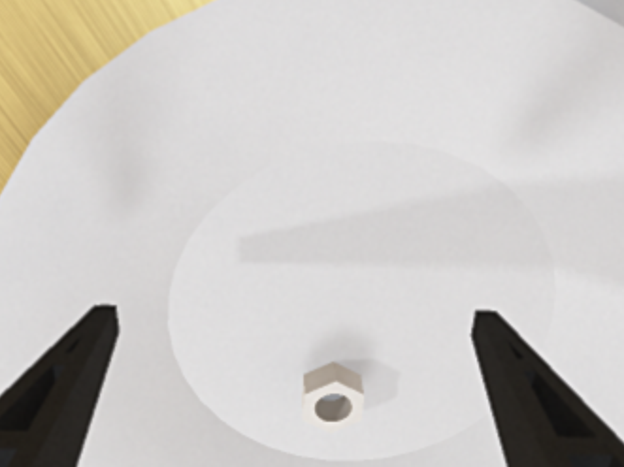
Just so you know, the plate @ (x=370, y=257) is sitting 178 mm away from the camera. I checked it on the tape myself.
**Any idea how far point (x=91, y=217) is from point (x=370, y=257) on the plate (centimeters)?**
Roughly 7.1 centimetres.

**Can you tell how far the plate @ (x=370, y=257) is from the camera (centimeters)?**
17.8 centimetres.

